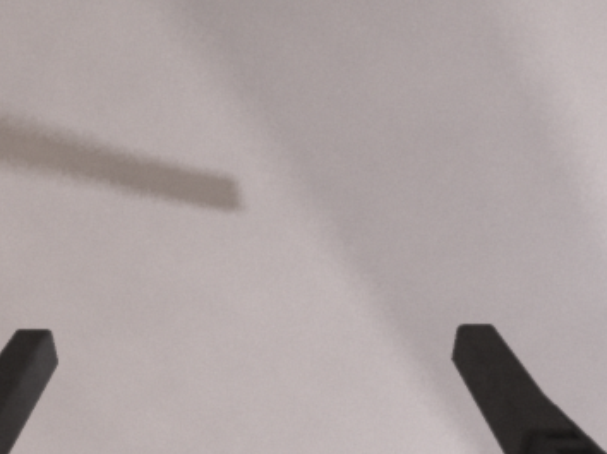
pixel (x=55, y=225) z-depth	0.162 m
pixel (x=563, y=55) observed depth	0.142 m
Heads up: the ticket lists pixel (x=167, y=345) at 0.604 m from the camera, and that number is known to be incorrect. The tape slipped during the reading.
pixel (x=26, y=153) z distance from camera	0.158 m
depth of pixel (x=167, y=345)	0.169 m
